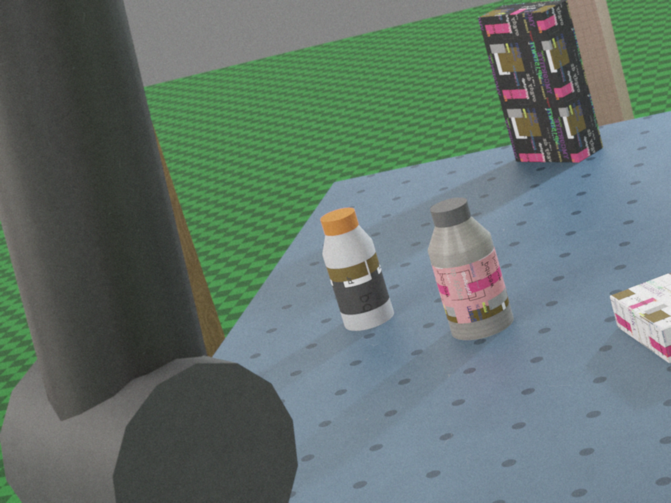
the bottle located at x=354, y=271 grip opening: 4 centimetres
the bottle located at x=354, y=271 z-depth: 132 centimetres
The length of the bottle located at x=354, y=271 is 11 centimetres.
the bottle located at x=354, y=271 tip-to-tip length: 11 centimetres
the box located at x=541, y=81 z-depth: 169 centimetres
